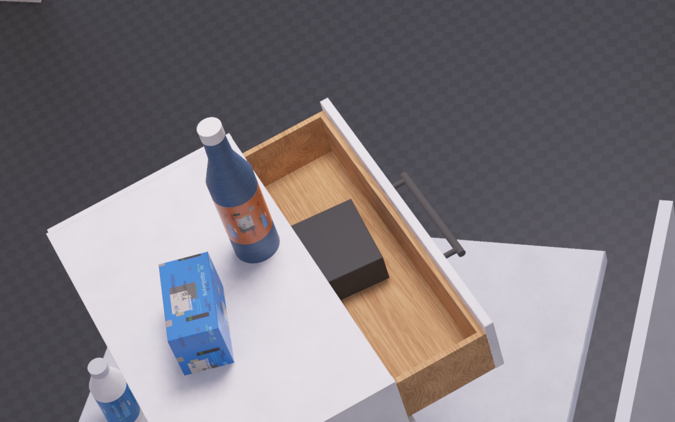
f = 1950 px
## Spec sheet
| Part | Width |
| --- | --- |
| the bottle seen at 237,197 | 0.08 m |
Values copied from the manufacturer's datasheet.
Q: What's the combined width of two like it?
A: It works out to 0.16 m.
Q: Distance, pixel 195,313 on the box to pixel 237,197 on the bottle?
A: 0.21 m
